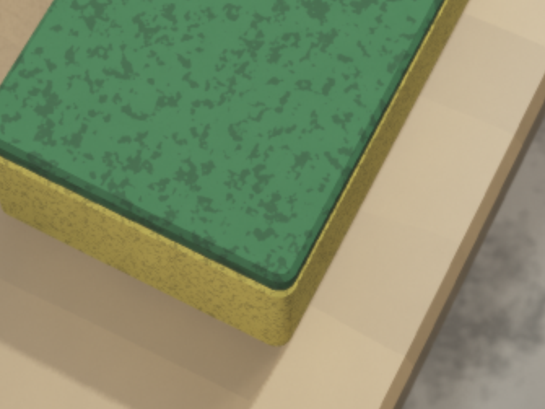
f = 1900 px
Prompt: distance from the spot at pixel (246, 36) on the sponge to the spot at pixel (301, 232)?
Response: 35 mm

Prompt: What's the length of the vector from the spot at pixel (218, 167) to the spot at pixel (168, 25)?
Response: 26 mm

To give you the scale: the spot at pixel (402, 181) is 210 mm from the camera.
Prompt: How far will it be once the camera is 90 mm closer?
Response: 120 mm

